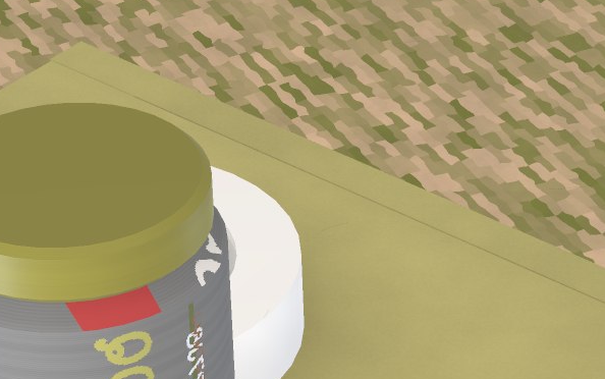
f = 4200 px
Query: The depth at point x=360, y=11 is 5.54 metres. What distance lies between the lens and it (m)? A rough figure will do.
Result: 5.54 metres
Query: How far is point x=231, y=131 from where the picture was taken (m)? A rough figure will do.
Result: 1.65 metres
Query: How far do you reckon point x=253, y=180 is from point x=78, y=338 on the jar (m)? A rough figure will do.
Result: 0.36 metres
